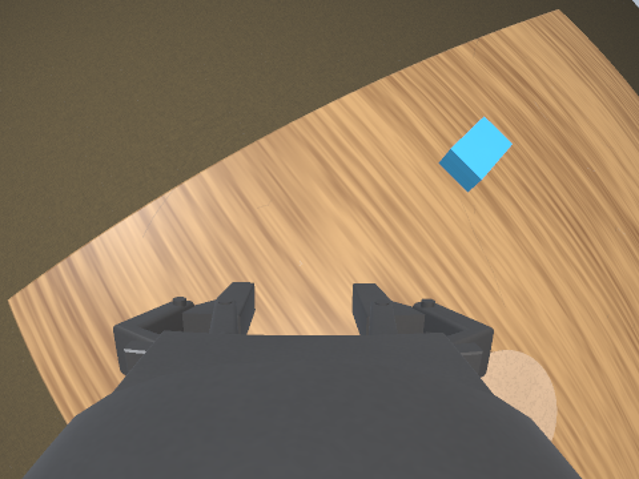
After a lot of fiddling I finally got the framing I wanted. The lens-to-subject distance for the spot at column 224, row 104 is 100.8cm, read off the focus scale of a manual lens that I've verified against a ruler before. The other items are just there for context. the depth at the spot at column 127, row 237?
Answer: 18.3cm.
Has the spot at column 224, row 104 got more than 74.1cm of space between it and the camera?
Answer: Yes.
